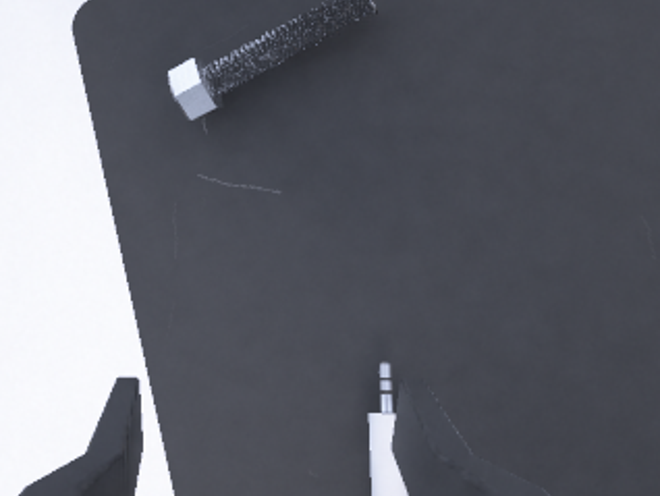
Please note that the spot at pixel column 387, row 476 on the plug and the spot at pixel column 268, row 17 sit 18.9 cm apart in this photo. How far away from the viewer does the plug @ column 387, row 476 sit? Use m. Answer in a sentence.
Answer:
That's 0.193 m.
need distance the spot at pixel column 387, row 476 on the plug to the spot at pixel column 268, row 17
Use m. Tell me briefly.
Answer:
Based on your figure, 0.189 m.
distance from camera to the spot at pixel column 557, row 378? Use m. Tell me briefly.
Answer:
Depth: 0.199 m.
